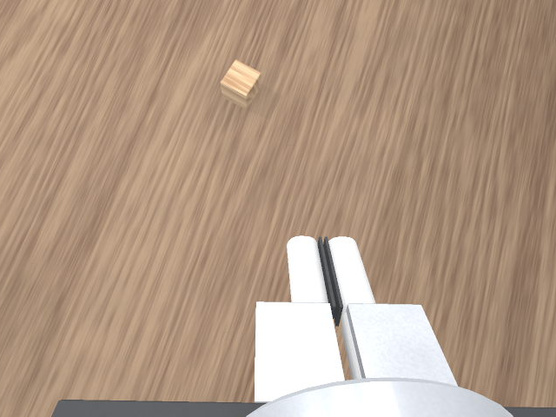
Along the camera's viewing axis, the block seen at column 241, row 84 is 0.351 meters out.
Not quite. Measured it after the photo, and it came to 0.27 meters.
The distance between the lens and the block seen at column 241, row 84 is 0.27 meters.
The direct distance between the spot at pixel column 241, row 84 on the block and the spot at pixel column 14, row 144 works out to 0.183 meters.
